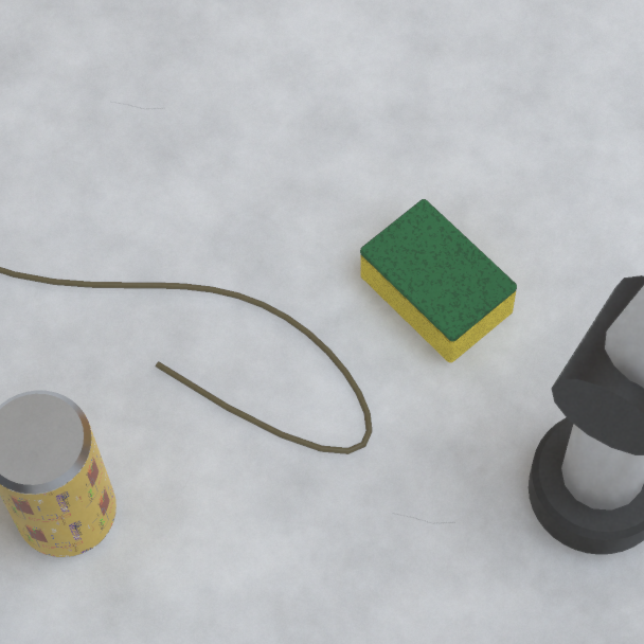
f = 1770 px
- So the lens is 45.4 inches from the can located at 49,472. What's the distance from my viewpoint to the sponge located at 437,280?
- Depth: 51.8 inches.
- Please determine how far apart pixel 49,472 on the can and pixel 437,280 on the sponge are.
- Straight line: 13.3 inches.
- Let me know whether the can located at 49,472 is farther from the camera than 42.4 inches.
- Yep
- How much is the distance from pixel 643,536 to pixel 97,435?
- 15.9 inches
